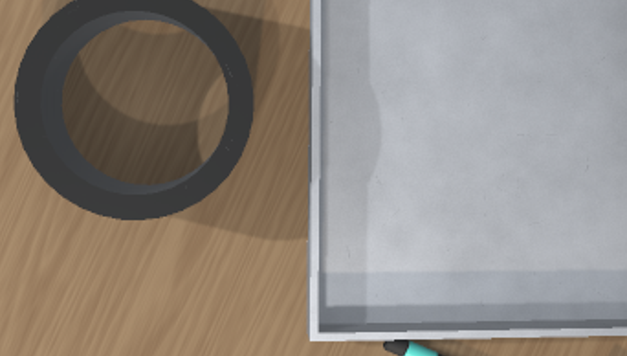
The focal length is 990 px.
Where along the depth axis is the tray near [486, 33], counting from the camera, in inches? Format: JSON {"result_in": 18.4}
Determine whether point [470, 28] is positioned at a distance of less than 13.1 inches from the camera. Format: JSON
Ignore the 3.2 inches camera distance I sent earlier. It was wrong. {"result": false}
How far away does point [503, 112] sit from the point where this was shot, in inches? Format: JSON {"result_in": 18.5}
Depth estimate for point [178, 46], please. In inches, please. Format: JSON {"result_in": 18.1}
